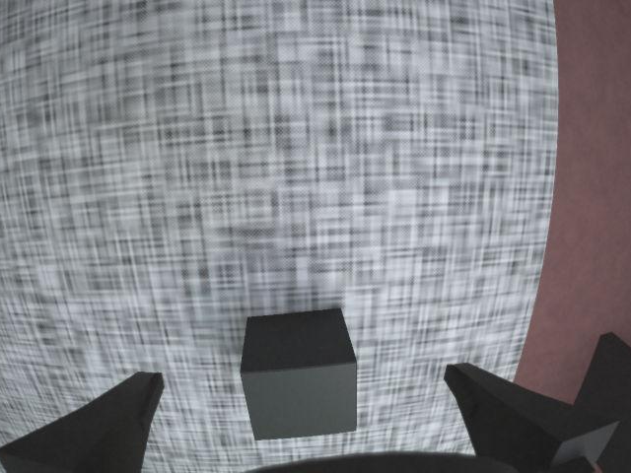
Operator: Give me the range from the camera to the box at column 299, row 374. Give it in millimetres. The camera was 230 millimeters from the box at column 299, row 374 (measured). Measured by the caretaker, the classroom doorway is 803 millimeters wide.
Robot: 230
